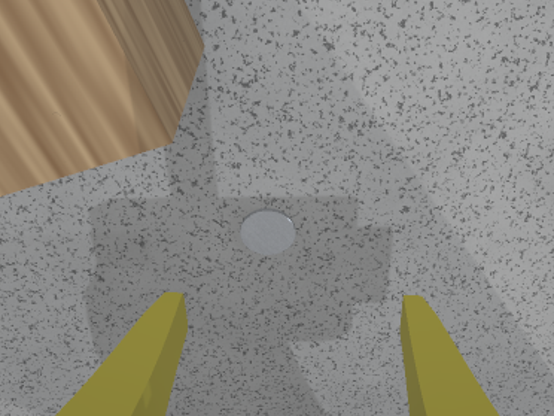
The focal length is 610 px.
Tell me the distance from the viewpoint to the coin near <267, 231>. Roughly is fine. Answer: 21 cm
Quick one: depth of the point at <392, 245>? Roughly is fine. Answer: 21 cm
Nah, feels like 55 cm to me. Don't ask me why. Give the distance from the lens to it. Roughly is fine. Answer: 21 cm
